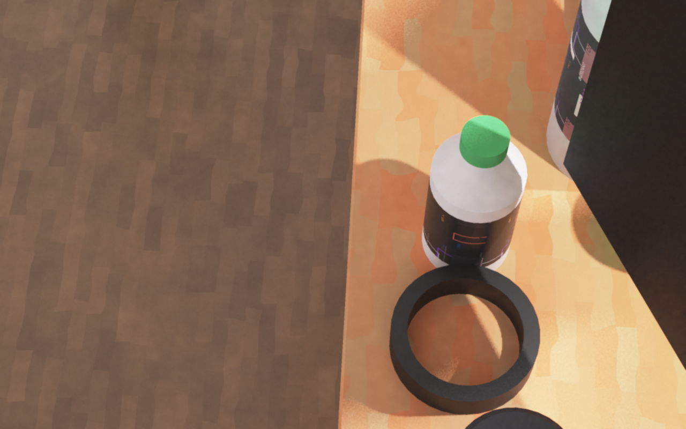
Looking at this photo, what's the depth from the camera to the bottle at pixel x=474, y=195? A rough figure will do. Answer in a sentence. The depth is 85 cm.
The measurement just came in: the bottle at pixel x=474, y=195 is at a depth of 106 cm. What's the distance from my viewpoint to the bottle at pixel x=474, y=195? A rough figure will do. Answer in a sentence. The depth is 106 cm.
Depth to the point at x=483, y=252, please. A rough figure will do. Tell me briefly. 113 cm.
